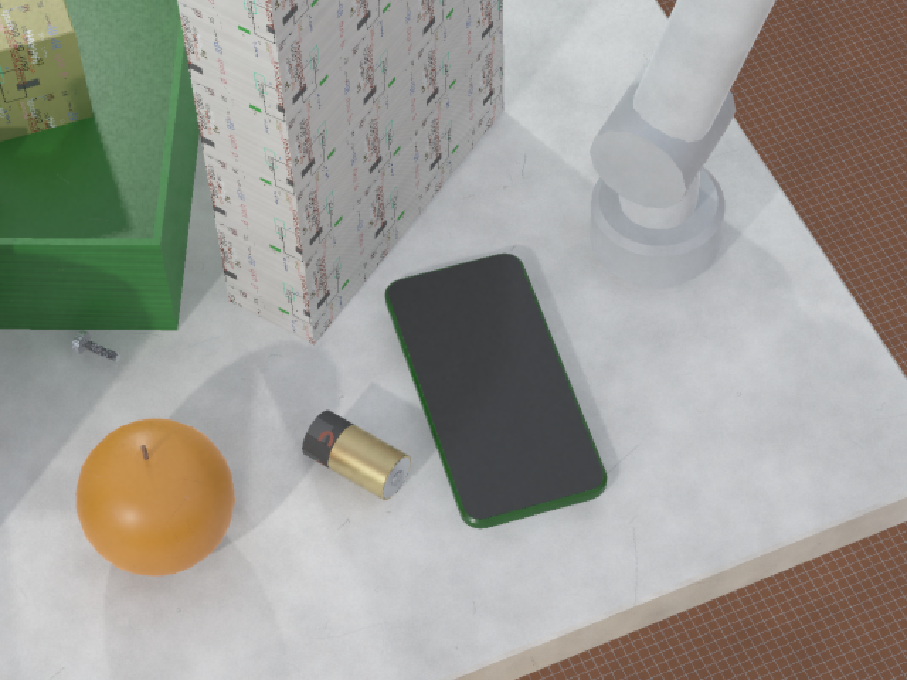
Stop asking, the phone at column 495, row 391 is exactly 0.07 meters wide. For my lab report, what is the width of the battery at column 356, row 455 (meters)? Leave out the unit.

0.02

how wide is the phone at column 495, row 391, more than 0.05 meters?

yes

